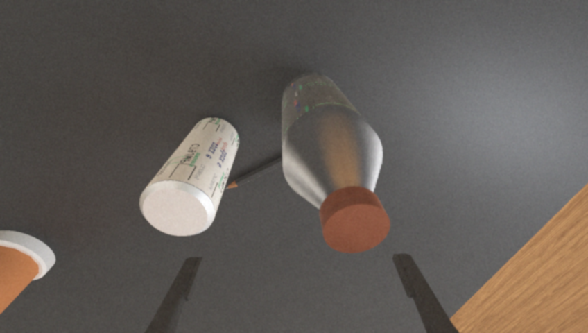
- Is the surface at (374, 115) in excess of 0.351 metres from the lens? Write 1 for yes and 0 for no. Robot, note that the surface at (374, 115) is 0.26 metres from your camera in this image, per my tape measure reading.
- 0
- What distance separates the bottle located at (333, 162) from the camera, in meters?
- 0.115 metres
